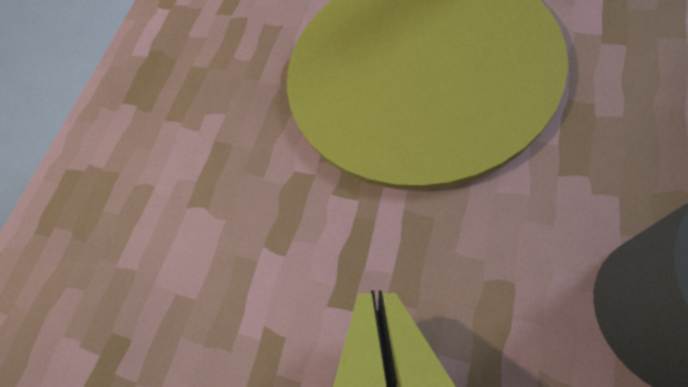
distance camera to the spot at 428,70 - 0.145m
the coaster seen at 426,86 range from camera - 0.143m
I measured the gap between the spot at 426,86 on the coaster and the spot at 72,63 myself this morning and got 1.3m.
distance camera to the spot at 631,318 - 0.09m
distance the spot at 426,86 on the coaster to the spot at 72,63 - 1.3m
